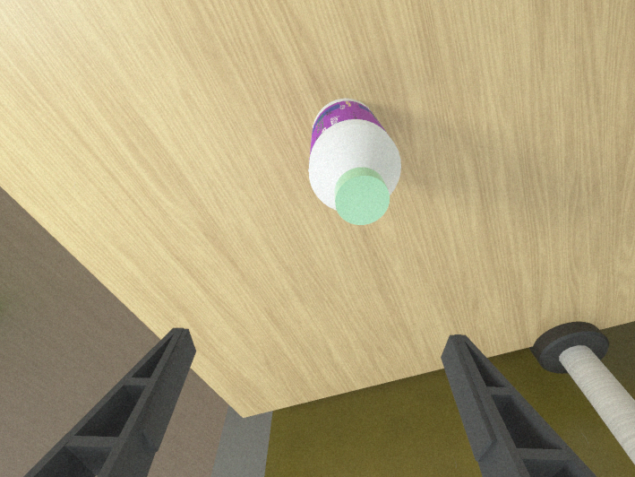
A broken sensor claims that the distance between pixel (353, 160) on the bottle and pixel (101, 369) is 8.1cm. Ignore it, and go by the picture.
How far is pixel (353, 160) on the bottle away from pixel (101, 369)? about 188.5cm
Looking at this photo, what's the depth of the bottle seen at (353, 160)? about 18.2cm
